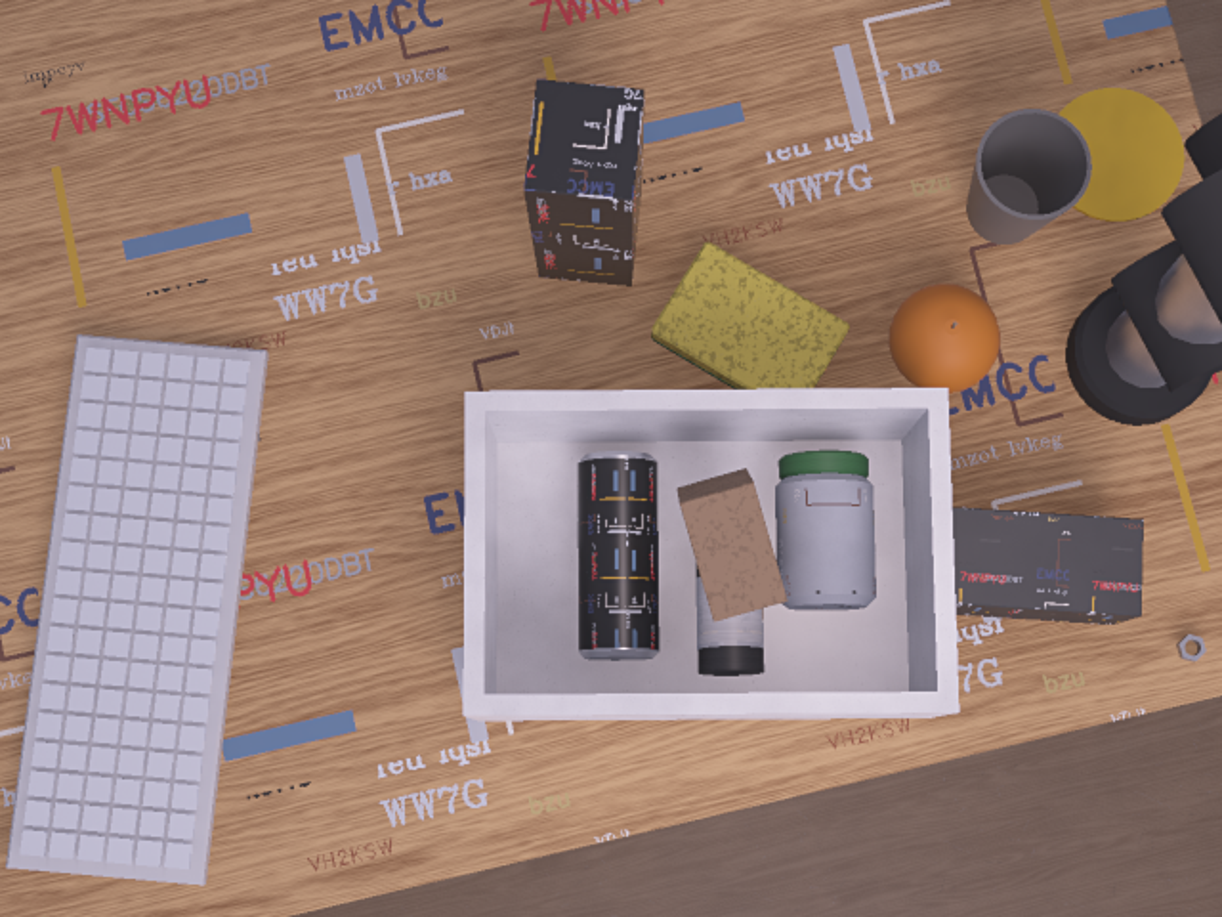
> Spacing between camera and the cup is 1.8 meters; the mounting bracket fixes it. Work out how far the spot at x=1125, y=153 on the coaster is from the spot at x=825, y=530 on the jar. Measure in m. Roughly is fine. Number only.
0.5
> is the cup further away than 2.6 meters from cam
no
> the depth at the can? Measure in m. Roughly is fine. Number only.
1.7
